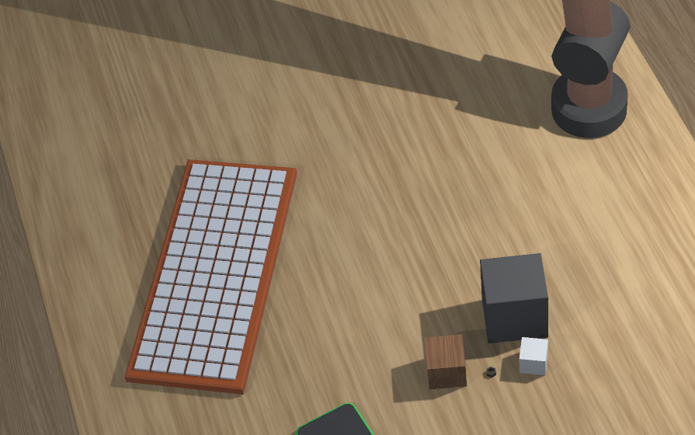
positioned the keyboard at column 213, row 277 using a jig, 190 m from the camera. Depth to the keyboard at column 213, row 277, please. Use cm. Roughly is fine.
That 190 m doesn't fit this picture. I'd estimate 193 centimetres.
